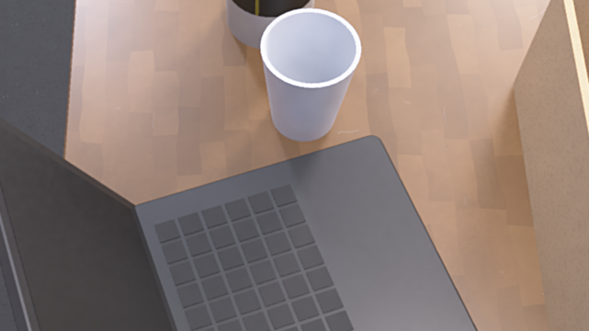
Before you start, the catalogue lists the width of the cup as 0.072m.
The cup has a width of 0.072m.
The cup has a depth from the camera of 0.718m.
